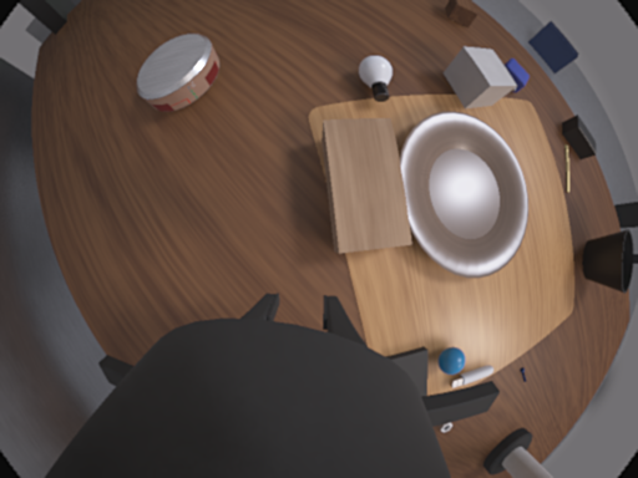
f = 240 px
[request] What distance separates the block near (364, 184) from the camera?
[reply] 14.9 centimetres
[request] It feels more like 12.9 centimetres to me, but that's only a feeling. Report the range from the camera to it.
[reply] 14.9 centimetres
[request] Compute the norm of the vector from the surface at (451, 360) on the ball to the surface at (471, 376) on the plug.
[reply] 5.1 centimetres
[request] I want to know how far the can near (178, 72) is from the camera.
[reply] 14.7 centimetres
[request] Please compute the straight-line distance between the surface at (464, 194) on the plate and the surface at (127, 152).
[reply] 33.1 centimetres
